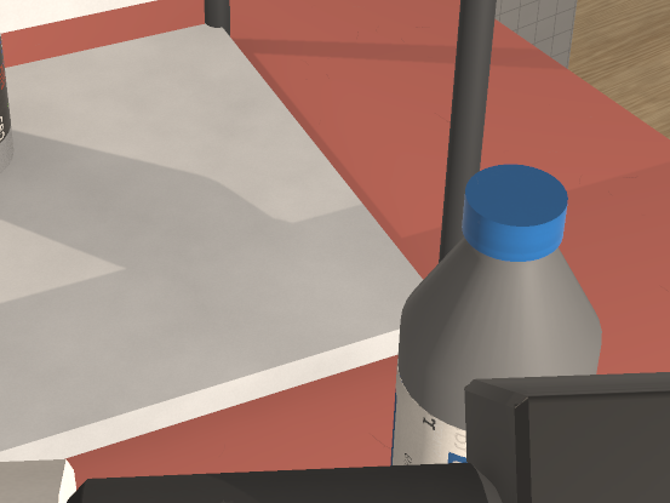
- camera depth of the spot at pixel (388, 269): 71 centimetres
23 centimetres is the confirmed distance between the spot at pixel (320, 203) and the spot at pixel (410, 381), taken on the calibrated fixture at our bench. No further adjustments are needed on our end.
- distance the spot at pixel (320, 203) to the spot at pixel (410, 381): 23 centimetres
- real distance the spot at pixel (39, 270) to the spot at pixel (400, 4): 29 centimetres
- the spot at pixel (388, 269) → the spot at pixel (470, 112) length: 11 centimetres
